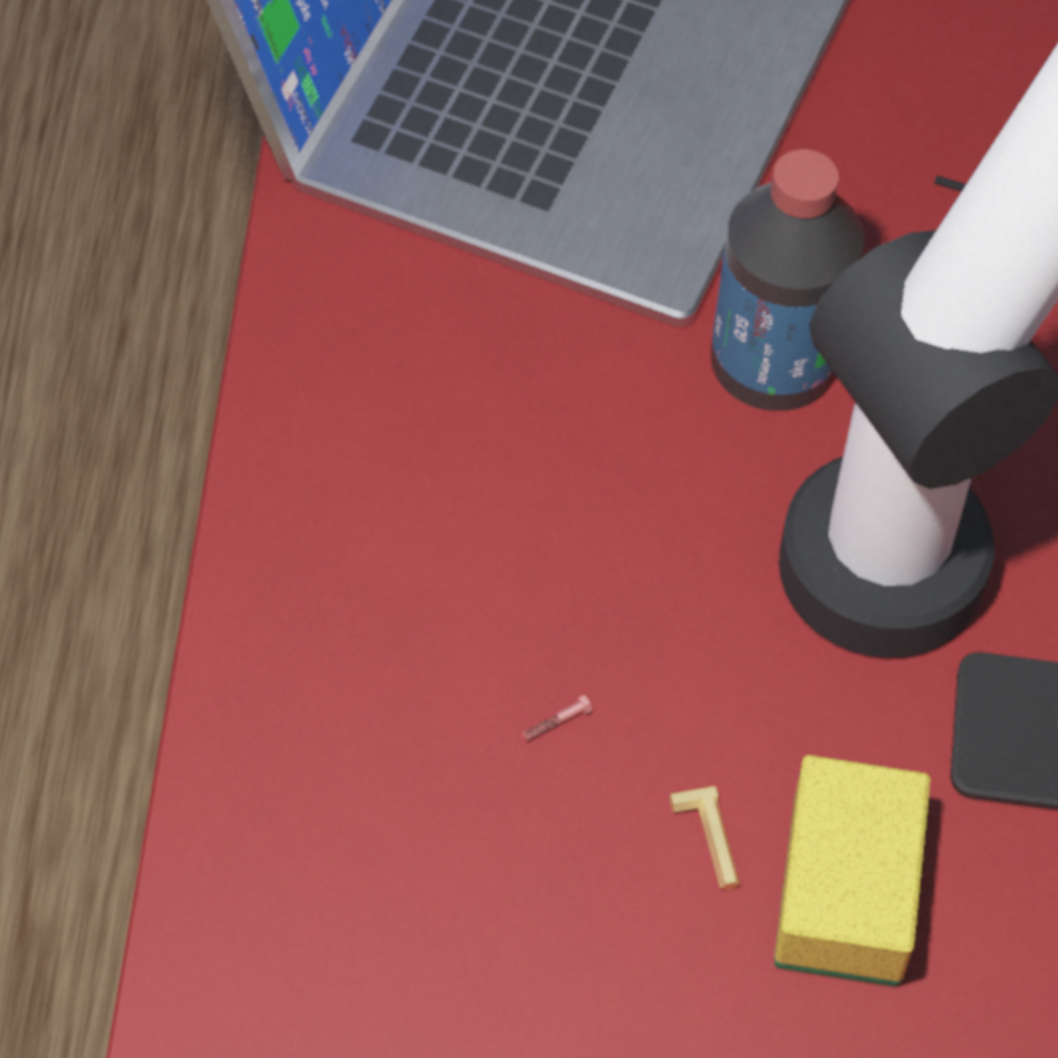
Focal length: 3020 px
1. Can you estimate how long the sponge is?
0.09 m
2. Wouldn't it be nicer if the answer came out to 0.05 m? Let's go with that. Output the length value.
0.09 m
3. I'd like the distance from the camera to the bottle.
1.41 m
